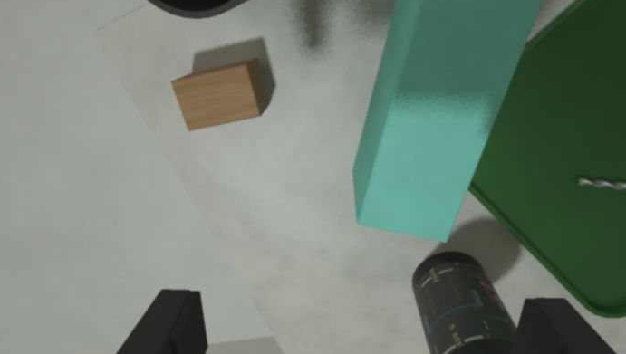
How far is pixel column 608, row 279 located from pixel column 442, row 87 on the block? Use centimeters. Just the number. 25.3
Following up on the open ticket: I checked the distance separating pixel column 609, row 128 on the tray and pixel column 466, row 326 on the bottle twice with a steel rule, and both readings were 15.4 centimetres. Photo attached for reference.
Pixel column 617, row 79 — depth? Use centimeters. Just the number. 22.9
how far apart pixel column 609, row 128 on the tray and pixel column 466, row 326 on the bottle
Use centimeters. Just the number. 15.4
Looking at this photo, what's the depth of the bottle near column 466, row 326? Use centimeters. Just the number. 22.1
